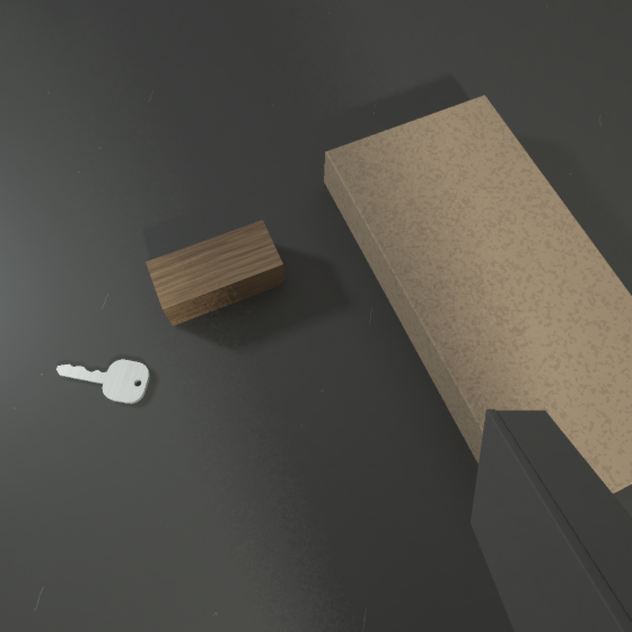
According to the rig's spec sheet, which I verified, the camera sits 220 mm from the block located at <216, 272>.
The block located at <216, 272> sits 220 mm from the camera.
